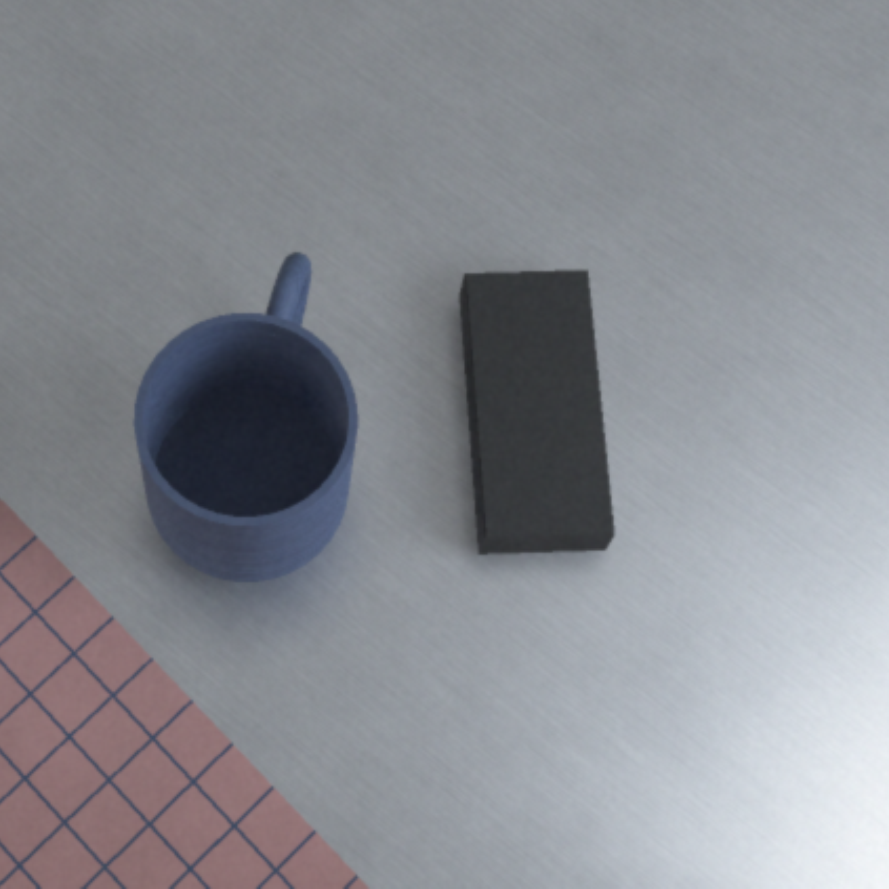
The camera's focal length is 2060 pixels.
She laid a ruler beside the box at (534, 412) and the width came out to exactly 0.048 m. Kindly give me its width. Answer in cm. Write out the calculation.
Real span ≈ 4.8 cm (as stated)
No estimate is needed, so the answer is 4.8 cm.
